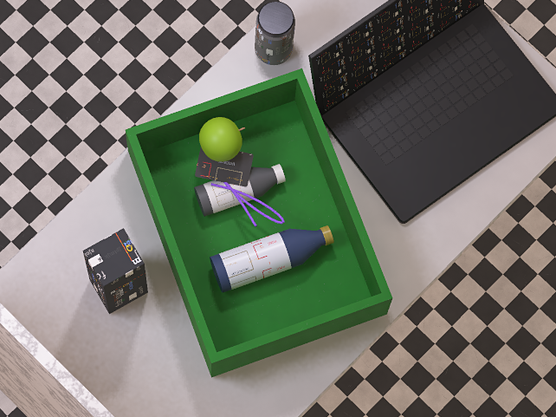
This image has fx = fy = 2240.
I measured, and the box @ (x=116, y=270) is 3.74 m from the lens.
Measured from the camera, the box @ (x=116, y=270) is 3.74 m away.
